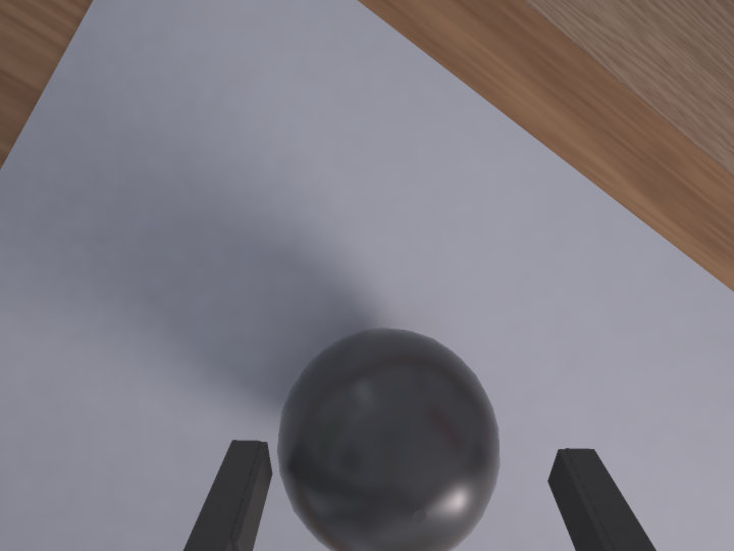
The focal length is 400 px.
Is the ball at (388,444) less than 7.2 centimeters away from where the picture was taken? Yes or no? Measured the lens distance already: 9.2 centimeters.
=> No.
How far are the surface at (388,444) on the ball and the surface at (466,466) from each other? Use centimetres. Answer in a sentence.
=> It comes to 2 centimeters.
